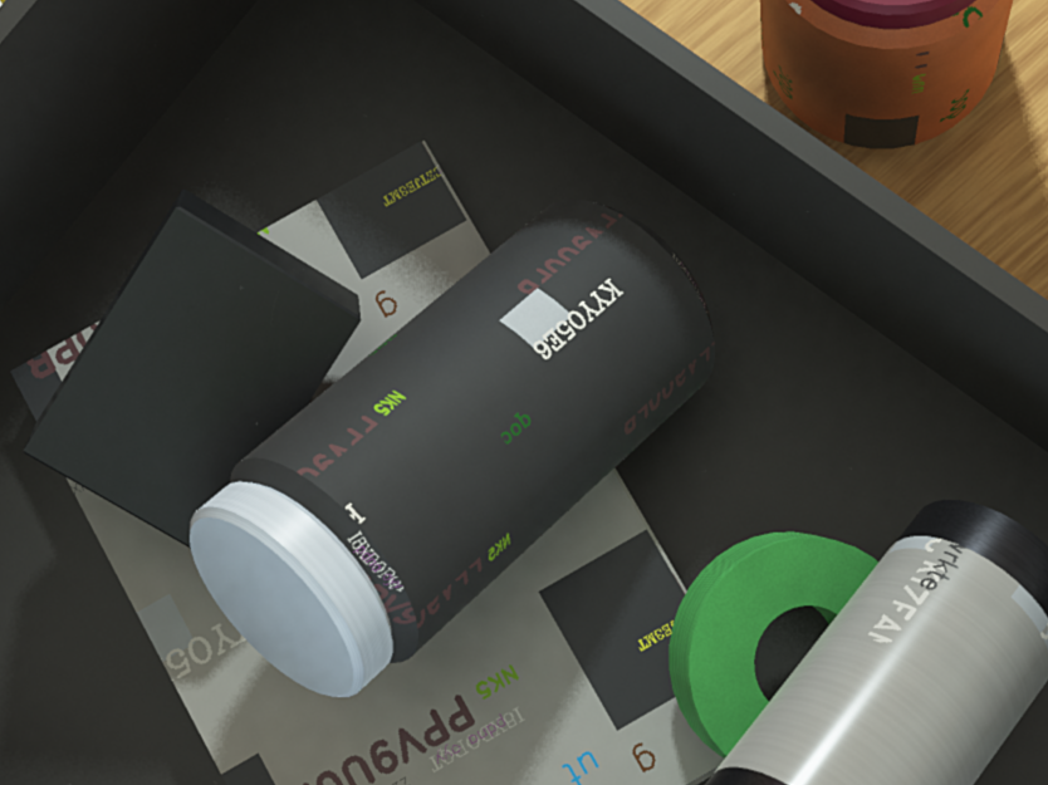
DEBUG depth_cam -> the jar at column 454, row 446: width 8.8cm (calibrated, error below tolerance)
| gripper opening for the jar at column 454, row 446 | 8.8cm |
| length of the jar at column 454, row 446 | 20.8cm |
